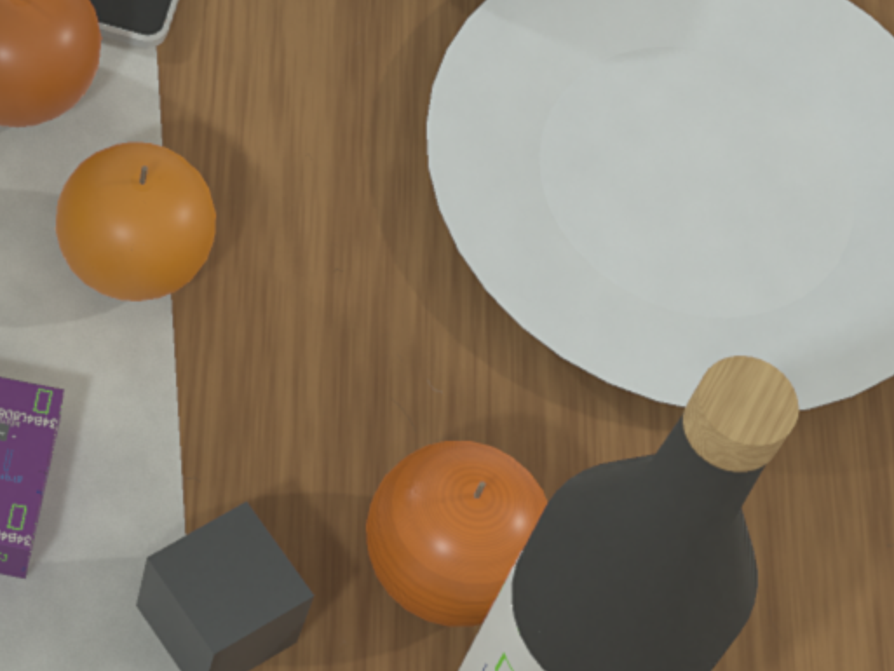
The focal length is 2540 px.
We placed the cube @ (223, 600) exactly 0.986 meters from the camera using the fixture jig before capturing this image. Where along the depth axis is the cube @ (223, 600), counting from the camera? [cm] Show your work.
Depth ~ 98.6 cm, as given
So the depth is 98.6 cm.
